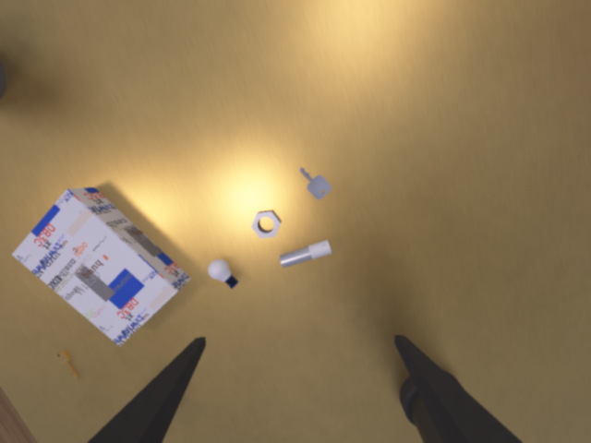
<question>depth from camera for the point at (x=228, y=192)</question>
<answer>~12 inches</answer>
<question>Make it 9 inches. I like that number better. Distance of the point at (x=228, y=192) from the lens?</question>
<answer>~12 inches</answer>
